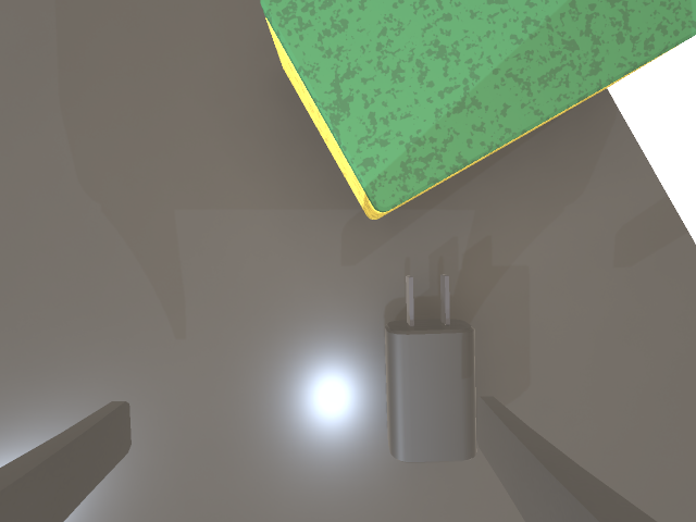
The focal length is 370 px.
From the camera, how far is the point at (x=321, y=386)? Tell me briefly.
Somewhere near 5.7 in.
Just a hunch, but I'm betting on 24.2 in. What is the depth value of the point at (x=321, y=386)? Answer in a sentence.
That's 5.7 in.
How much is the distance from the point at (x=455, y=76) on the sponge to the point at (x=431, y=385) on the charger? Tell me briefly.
Roughly 3.8 in.
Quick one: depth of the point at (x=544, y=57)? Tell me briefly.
4 in from the camera.
